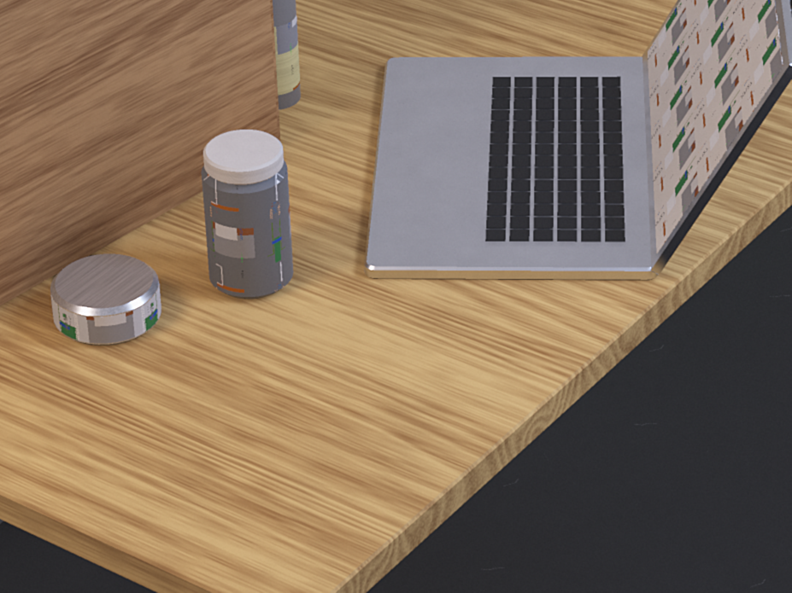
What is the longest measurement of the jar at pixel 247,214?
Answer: 0.4 ft.
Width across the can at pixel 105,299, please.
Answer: 0.3 ft.
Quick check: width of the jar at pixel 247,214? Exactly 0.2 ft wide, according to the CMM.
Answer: 0.2 ft.
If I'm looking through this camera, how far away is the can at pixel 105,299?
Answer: 6.8 ft.
